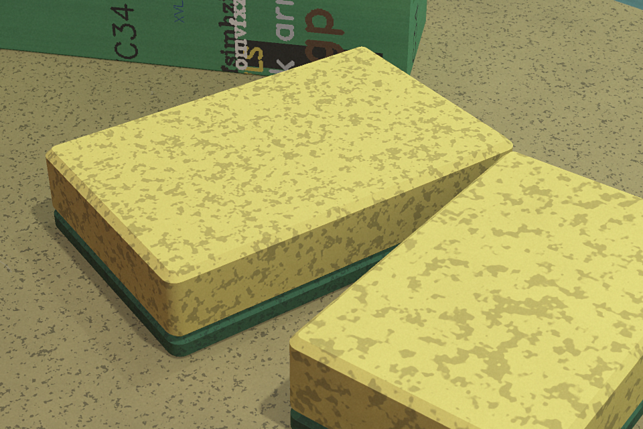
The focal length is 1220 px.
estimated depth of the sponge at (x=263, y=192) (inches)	12.8
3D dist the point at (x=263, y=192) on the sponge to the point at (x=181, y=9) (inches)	4.9
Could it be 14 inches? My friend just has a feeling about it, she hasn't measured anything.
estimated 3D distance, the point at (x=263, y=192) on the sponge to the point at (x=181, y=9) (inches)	4.9
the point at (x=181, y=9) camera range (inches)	16.7
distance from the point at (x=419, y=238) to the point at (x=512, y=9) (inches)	7.9
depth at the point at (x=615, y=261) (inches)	11.7
